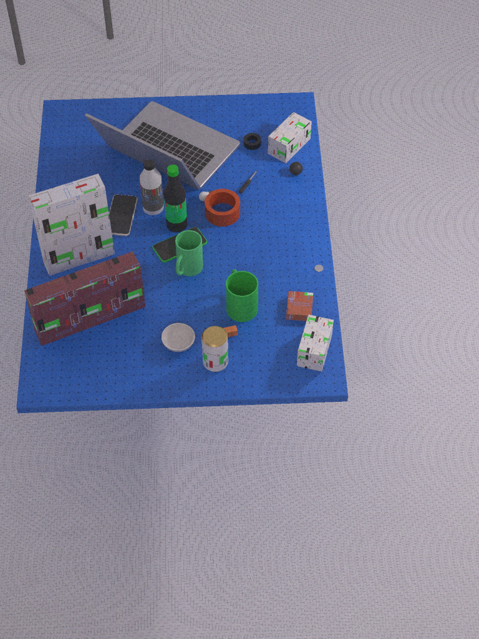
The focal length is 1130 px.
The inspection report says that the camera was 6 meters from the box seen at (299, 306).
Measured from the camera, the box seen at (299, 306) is 6 meters away.
